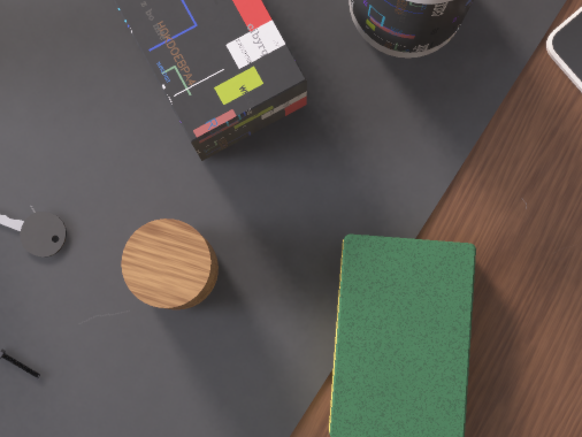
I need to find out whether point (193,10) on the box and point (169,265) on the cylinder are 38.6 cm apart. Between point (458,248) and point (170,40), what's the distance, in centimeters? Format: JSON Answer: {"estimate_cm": 18.4}
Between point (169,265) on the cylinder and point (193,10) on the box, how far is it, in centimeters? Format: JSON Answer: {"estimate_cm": 12.7}
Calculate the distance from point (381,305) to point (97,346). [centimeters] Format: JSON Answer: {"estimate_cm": 15.6}
